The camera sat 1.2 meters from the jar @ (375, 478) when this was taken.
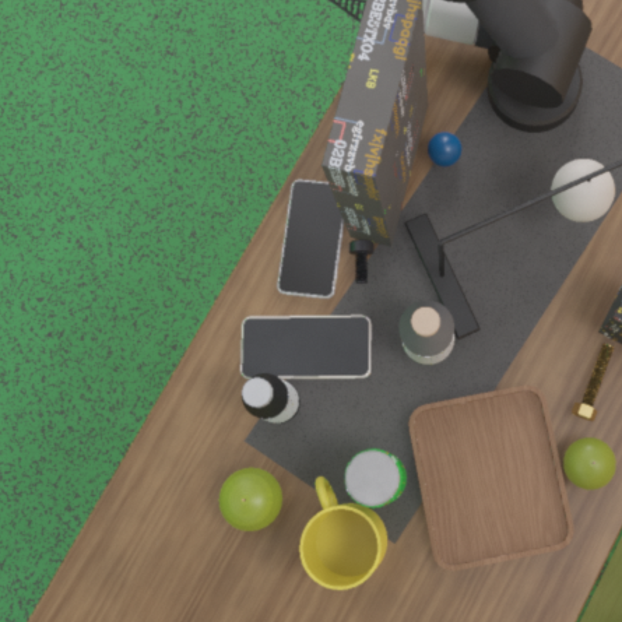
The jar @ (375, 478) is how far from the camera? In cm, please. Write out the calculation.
Distance from the camera = 120.0 cm (as stated)
Answer: 120.0 cm
